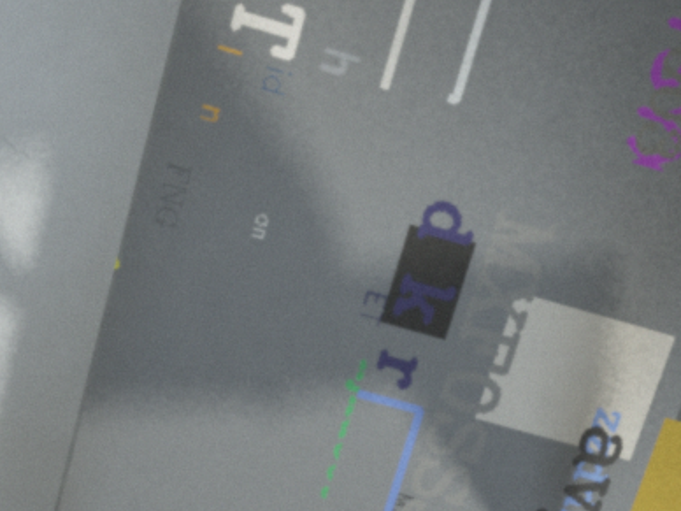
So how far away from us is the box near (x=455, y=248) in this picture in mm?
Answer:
Seen from the camera, the box near (x=455, y=248) lies at a depth of 113 mm.
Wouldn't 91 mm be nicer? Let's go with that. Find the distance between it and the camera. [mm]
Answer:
Relative to the camera, the box near (x=455, y=248) sits at a depth of 113 mm.
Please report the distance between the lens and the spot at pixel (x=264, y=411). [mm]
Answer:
The camera depth at the spot at pixel (x=264, y=411) is 117 mm.
